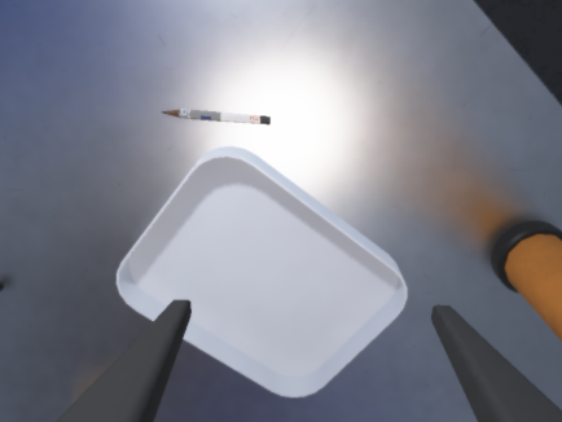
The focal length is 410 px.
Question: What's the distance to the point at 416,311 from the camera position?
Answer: 0.515 m.

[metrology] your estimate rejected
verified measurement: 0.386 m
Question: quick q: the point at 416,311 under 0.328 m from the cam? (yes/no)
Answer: No.

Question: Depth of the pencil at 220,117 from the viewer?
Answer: 0.313 m.

